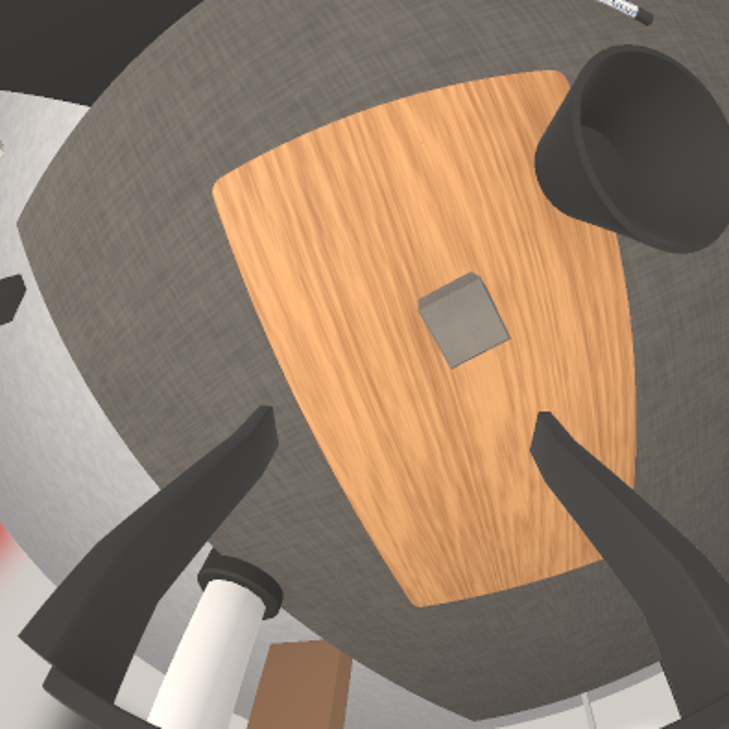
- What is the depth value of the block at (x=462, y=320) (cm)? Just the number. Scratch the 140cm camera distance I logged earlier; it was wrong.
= 16
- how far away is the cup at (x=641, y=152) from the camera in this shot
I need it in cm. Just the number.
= 12
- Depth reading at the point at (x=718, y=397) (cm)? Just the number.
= 18
